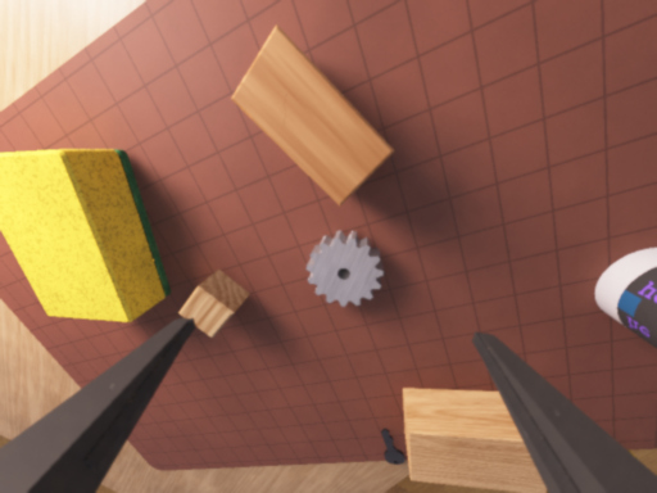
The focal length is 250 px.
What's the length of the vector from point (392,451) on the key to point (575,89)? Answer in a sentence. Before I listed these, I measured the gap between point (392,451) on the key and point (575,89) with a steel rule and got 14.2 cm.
I'll go with the given 14.2 cm.
